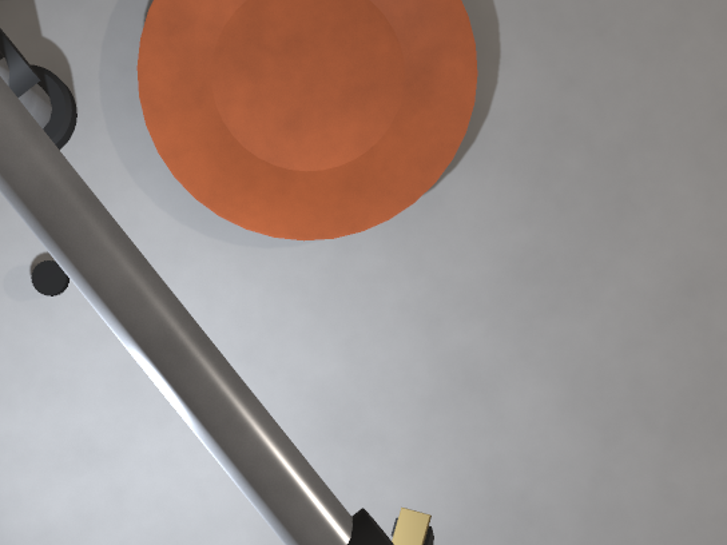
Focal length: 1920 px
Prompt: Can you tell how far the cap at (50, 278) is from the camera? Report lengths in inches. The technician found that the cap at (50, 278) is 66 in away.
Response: 66 in.

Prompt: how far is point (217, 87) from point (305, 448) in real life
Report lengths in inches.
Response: About 12.9 in.

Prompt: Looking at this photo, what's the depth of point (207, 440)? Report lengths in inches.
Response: About 49.1 in.

